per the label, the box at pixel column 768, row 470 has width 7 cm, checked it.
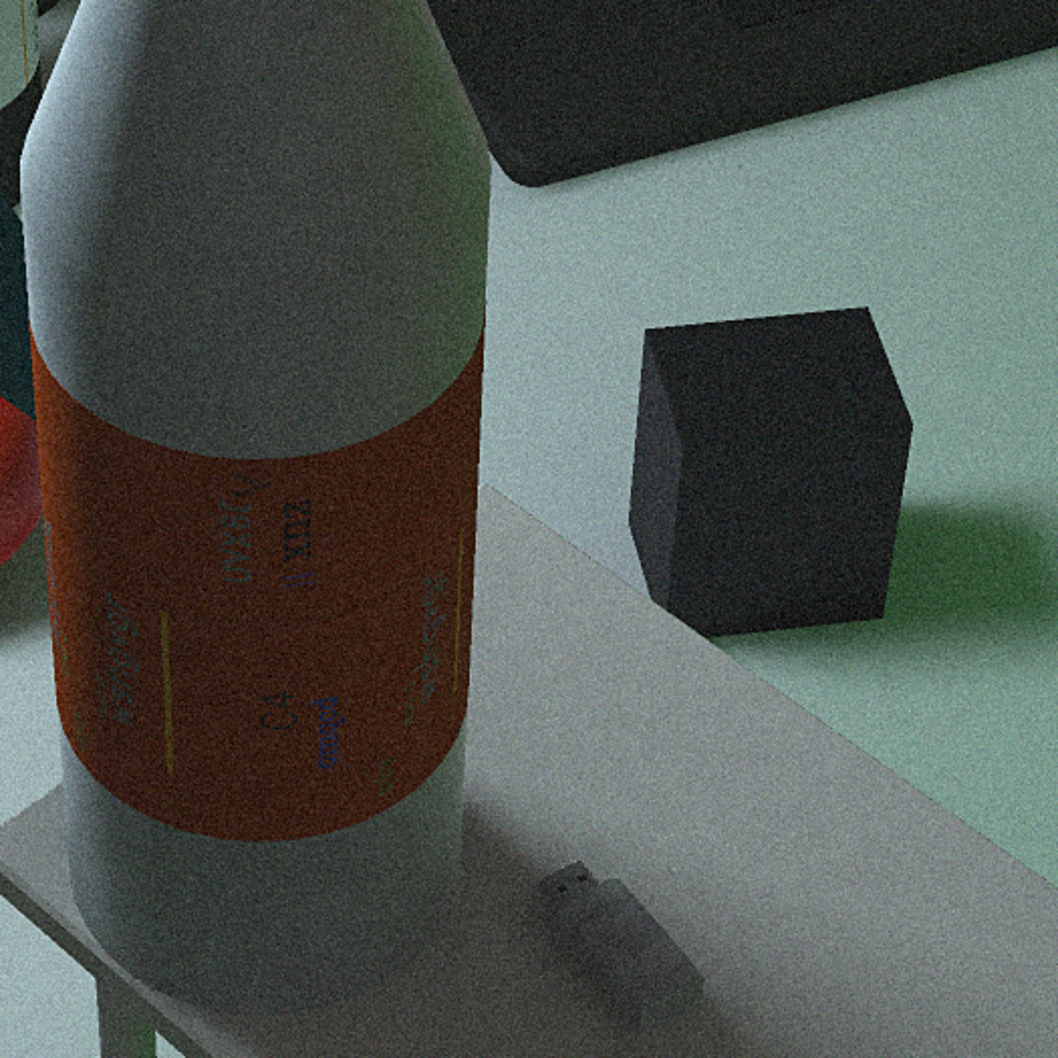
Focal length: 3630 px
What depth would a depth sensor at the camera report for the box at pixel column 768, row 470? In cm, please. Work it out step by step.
Physical size = 7.0 cm (given)
Endpoints: (631, 487), (906, 460)
Size in the image = √((906 - 631)² + (487 - 460)²) = 276 px
Distance from the camera = focal length · physical size / size in the image = 3630 · 7.0 / 276 = 92.1 cm
